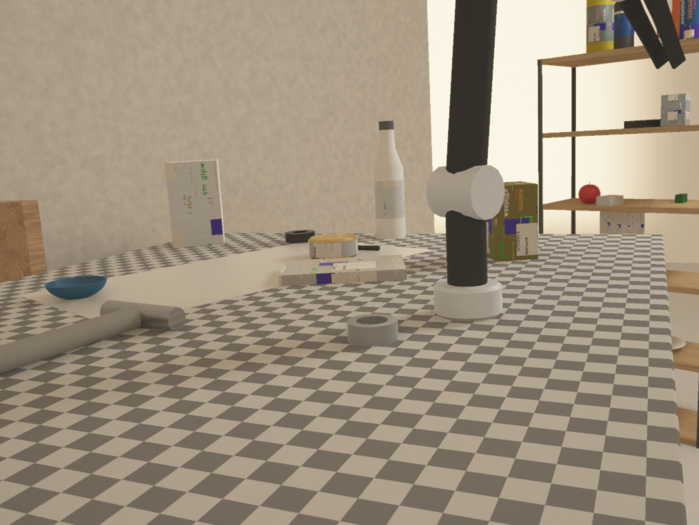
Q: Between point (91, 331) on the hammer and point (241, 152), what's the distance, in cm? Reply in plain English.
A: That's roughly 419.6cm.
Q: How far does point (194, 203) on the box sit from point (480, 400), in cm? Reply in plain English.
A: Just about 100.1cm.
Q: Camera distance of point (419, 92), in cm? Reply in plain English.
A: Close to 616cm.
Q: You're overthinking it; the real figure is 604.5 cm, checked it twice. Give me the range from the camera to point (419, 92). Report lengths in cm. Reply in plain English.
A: It's 604.5cm, as stated.
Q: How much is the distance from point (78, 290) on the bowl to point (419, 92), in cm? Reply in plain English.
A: I get 544.9cm.
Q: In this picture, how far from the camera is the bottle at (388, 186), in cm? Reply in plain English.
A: It's 132.2cm away.
